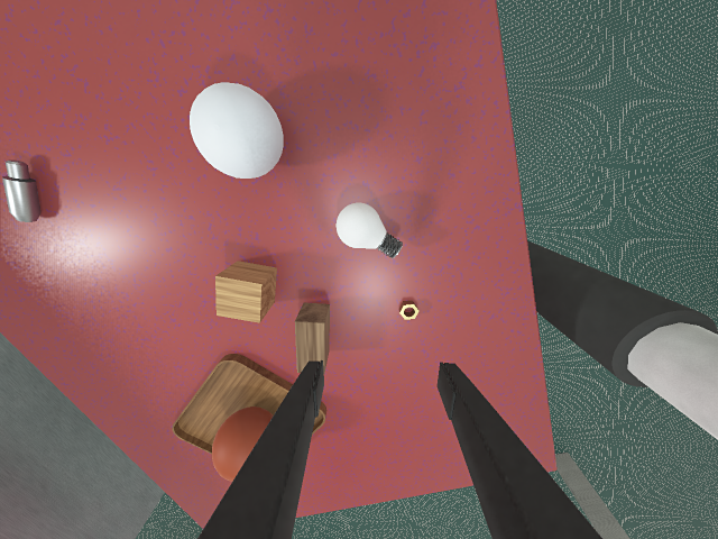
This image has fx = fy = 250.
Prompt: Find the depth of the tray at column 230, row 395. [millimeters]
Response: 292 millimeters

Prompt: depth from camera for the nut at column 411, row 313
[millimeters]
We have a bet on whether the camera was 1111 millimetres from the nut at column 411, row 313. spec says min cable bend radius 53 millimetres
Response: 244 millimeters

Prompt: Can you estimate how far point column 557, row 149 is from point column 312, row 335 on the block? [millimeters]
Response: 1174 millimeters

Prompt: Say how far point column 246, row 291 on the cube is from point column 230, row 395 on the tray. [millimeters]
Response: 169 millimeters

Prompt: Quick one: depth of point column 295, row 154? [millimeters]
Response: 199 millimeters

